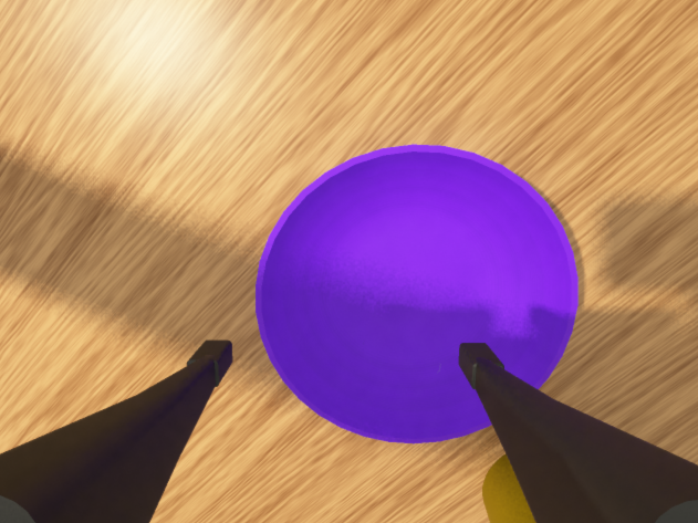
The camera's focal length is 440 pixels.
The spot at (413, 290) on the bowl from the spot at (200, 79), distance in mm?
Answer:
Around 151 millimetres, point to point.
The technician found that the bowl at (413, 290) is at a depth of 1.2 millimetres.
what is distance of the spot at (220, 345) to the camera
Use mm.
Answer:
Roughly 124 millimetres from the viewpoint.
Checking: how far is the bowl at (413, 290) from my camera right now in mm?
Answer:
Roughly 238 millimetres. The 1.2 millimetres figure must have the wrong number or unit.
